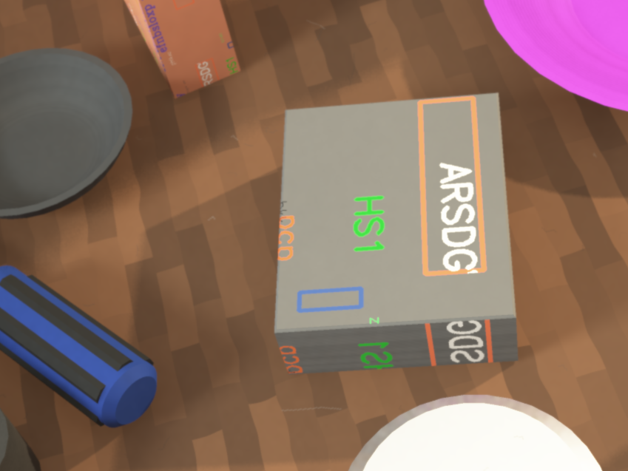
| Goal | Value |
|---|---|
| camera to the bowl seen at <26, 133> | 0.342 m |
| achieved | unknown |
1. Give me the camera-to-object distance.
About 0.487 m
